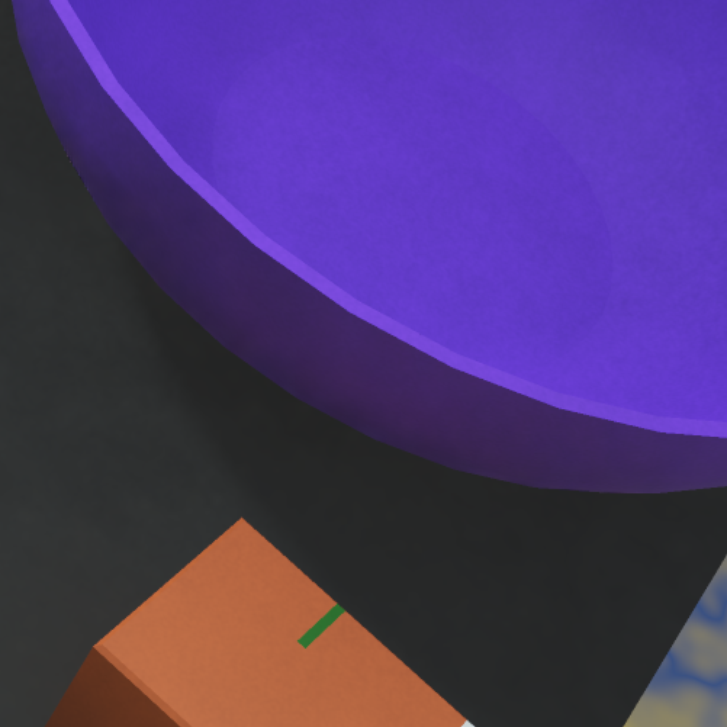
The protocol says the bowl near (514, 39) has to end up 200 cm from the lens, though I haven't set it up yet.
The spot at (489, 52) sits 60.2 cm from the camera.
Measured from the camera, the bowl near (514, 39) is 60.5 cm away.
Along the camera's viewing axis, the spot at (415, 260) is 56.1 cm out.
